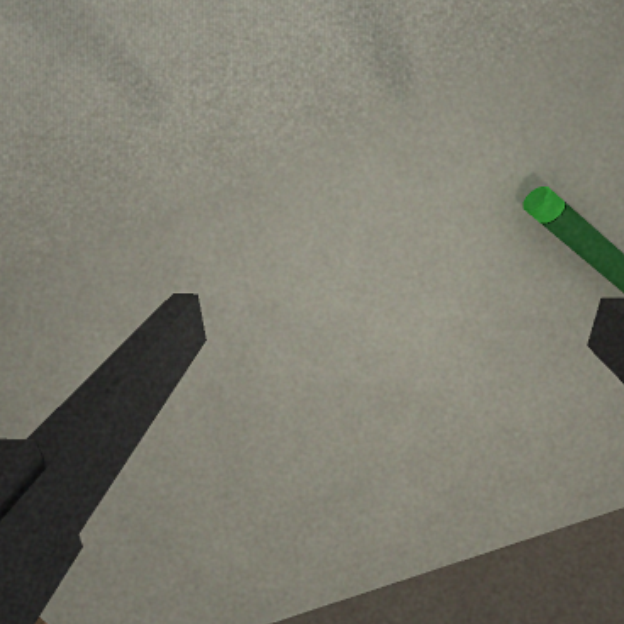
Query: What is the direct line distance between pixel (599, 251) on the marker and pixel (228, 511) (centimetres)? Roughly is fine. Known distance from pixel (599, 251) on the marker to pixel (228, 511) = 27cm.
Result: 27cm
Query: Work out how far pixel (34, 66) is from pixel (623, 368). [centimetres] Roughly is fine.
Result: 22cm
